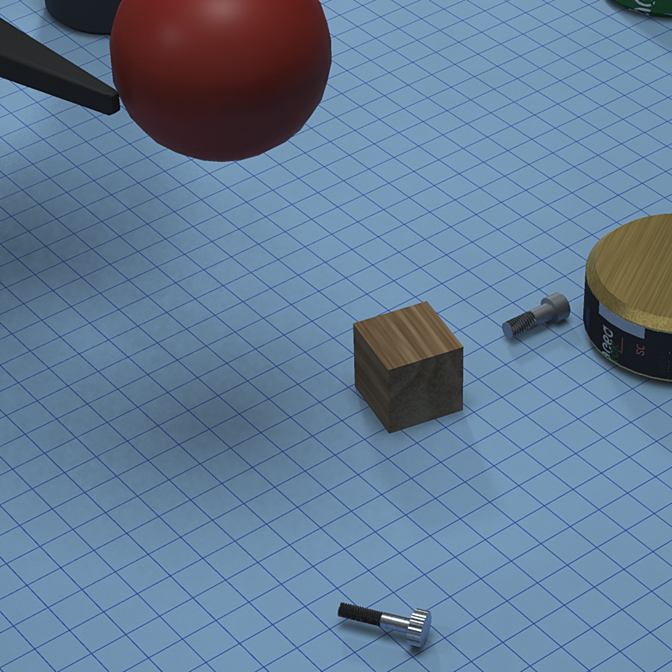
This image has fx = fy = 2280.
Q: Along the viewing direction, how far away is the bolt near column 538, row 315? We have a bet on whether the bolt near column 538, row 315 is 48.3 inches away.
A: 39.6 inches.
